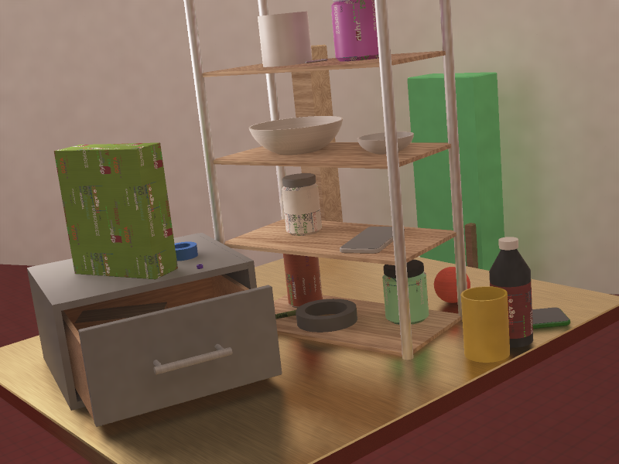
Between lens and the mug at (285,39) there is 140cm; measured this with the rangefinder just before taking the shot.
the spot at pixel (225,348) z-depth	121.1cm.
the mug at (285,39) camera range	140cm.
